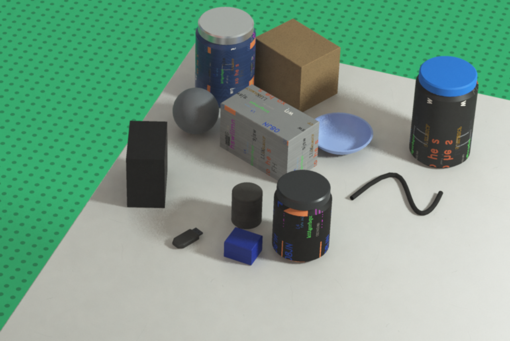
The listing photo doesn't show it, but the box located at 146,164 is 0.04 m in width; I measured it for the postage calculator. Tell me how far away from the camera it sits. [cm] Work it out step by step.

Physical size = 4.0 cm (your figure)
Edges: (126, 164), (167, 164)
Size in the image = 167 - 126 = 41 px
Focal length: about 1780 px
Distance from the camera = focal length * physical size / size in the image = 1780 * 4.0 / 41 = 173.7 cm
